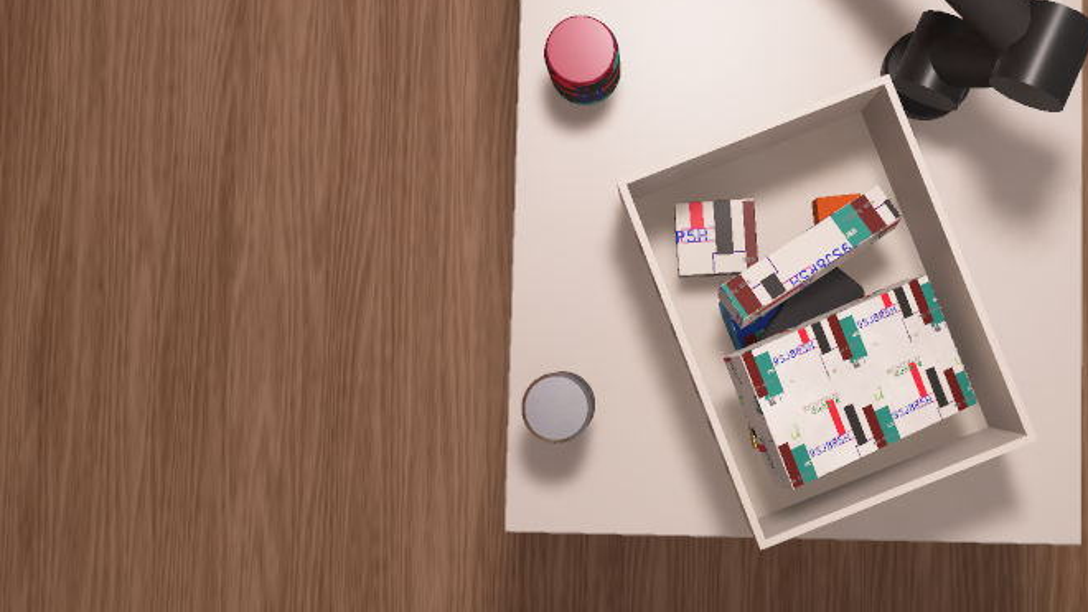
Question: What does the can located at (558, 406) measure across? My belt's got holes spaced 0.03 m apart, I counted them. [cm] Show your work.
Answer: Depth: about 149.9 cm
Opposite edges: (521, 407), (594, 407)
Size in the image = 594 - 521 = 73 px
Focal length: about 1430 px
Physical size = depth * size in the image / focal length = 149.9 * 73 / 1430 = 7.7 cm
